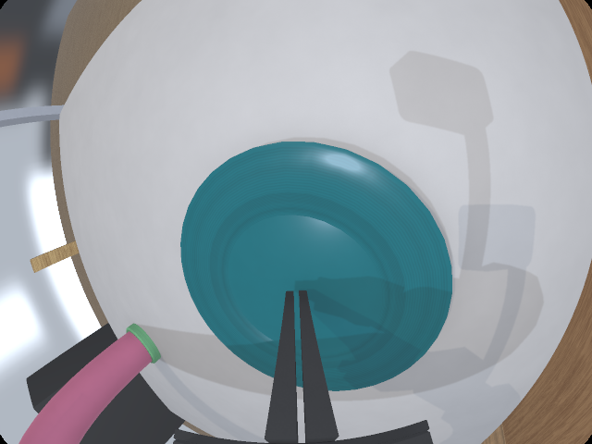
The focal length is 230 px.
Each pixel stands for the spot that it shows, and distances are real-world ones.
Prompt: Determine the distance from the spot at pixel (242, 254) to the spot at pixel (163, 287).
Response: 6.1 inches.

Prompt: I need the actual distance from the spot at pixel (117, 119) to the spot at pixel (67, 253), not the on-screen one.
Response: 48.5 inches.

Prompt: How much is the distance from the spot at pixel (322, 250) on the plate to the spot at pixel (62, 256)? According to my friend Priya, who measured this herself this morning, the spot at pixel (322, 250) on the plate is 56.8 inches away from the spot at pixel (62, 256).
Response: 56.8 inches.

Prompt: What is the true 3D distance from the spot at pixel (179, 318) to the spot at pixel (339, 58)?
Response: 12.8 inches.

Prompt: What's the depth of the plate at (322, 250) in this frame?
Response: 6 inches.

